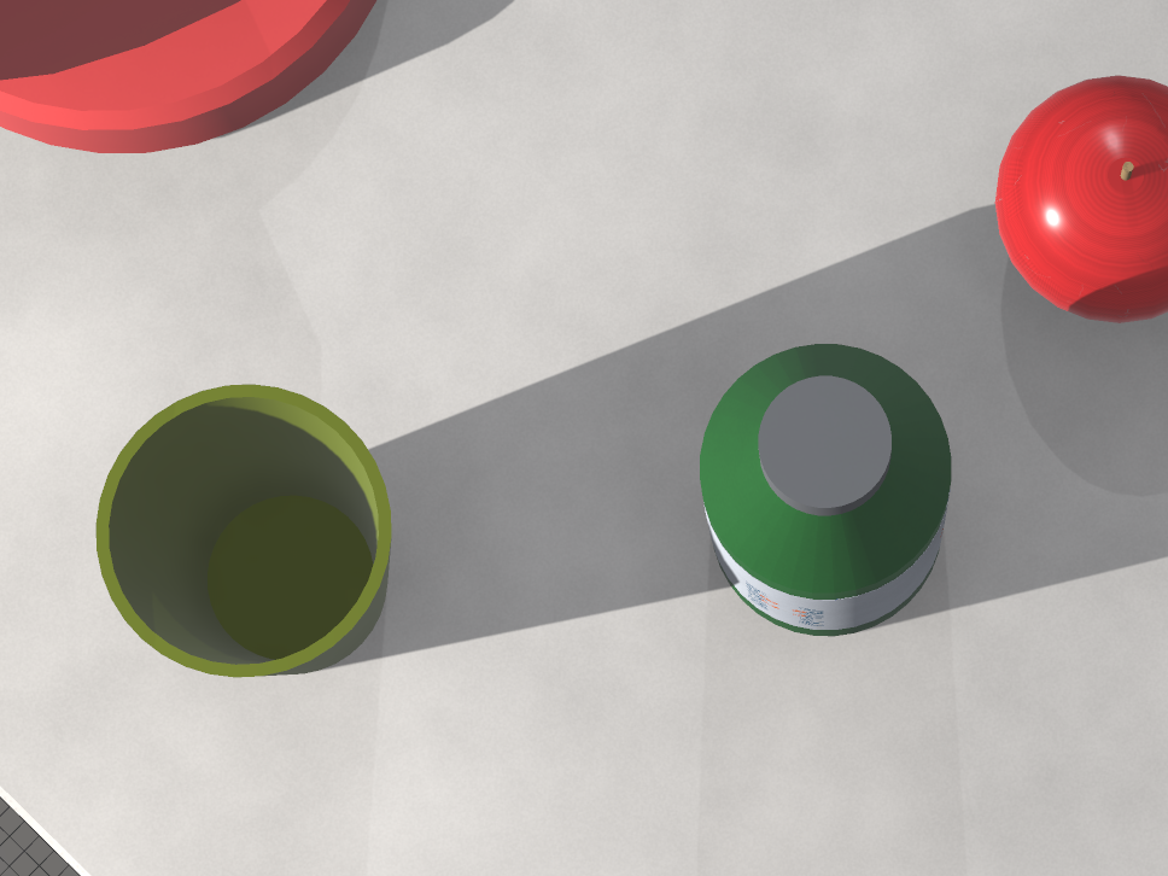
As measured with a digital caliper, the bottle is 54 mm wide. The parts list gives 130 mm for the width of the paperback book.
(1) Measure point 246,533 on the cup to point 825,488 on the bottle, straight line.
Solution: I get 184 mm.
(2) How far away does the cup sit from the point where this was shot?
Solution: That's 1088 mm.
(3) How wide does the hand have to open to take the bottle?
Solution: 54 mm
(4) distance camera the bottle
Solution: That's 967 mm.
